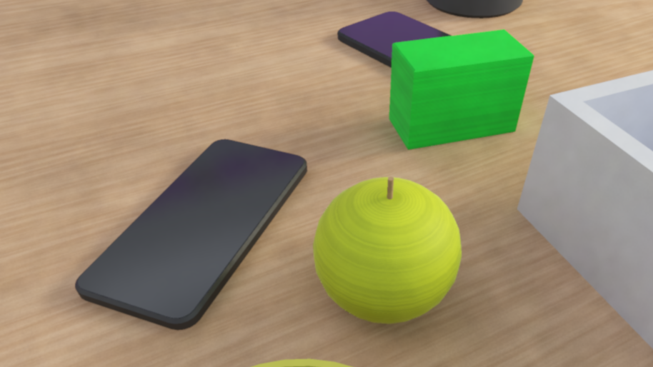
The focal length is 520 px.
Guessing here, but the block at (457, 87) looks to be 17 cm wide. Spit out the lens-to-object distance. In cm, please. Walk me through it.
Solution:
Real size ≈ 9.1 cm
Endpoints: (390, 97), (527, 80)
Size in pixels = √((527 - 390)² + (97 - 80)²) = 138 px
Depth = focal length × real size / size in pixels = 520 × 9.1 / 138 = 34.3 cm
